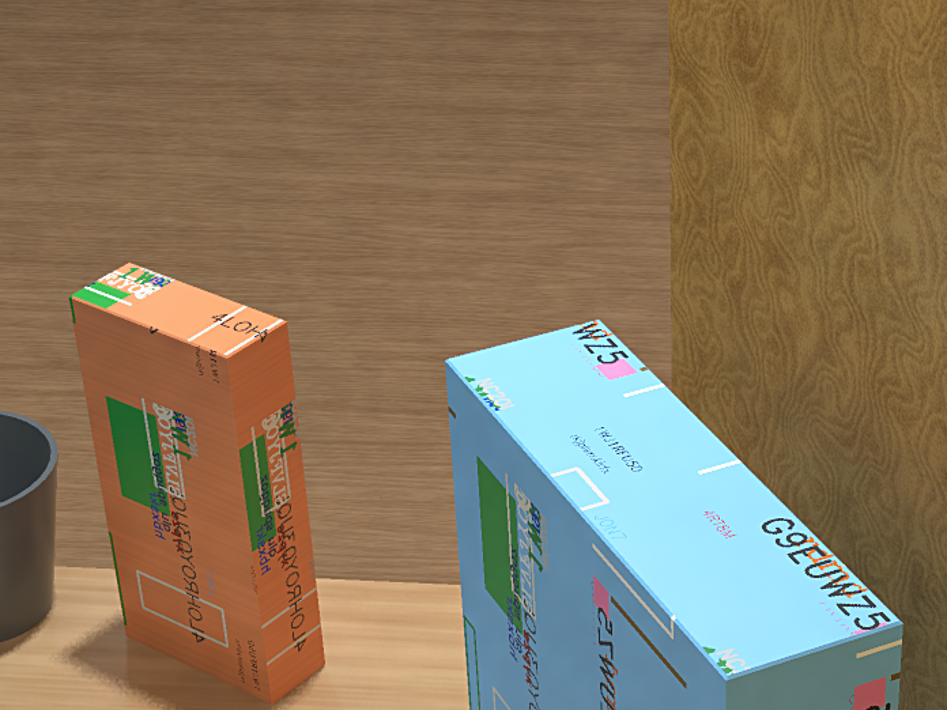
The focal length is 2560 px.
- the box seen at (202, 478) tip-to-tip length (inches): 7.2
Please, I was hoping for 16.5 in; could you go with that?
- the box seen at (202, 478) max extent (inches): 7.2
